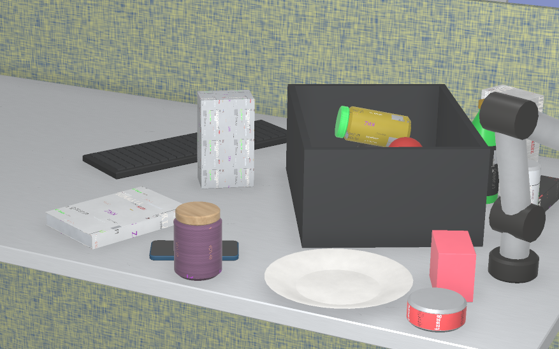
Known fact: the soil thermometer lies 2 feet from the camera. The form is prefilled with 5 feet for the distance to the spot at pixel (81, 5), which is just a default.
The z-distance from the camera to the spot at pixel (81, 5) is 10 feet.
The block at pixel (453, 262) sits 6 feet from the camera.
